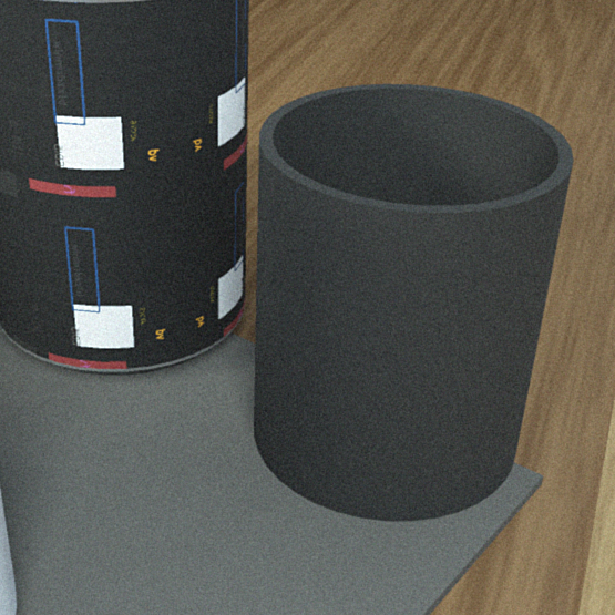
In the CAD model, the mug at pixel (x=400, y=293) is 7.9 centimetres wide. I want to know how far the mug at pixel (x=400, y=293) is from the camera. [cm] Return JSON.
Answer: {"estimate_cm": 27.3}
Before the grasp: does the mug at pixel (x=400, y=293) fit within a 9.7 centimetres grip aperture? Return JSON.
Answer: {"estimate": true}
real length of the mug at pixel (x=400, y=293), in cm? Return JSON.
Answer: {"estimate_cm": 12.9}
